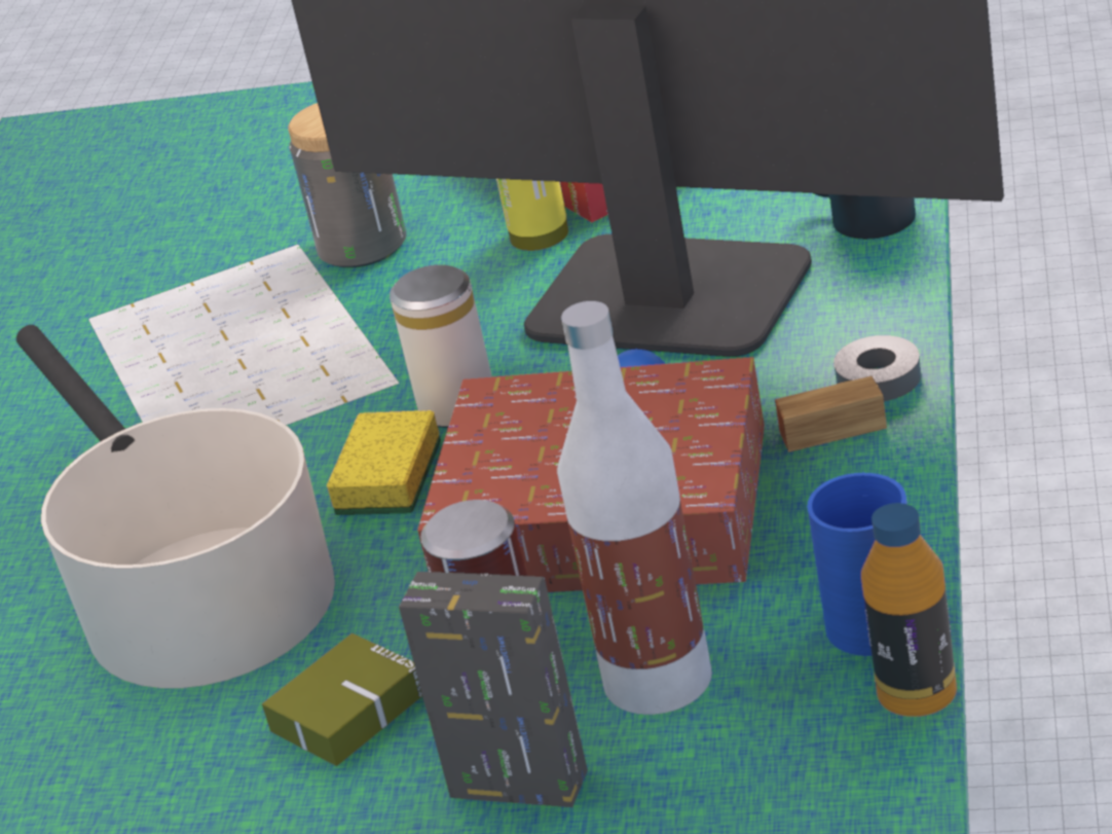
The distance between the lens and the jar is 2.25 meters.
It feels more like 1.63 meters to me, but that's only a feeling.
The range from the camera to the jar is 2.25 meters.
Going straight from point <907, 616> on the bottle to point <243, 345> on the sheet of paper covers 0.82 meters.
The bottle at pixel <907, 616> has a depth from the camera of 1.59 meters.
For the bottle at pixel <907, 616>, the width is 0.05 meters.
